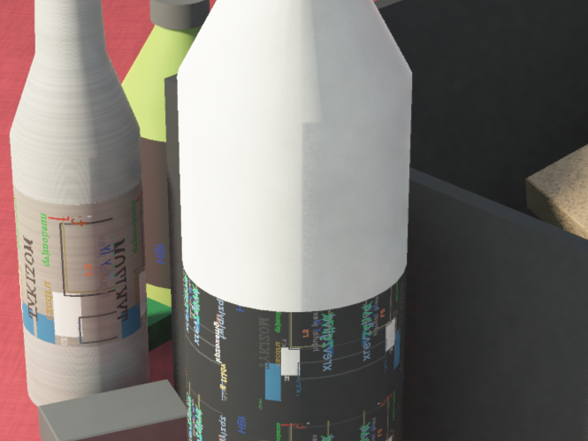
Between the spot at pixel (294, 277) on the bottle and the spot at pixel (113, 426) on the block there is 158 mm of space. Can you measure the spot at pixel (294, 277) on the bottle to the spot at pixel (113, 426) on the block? According to the information above, 158 mm.
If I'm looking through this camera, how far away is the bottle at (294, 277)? It's 546 mm away.
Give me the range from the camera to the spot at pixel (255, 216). Depth: 540 mm.
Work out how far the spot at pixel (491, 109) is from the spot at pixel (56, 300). 198 mm
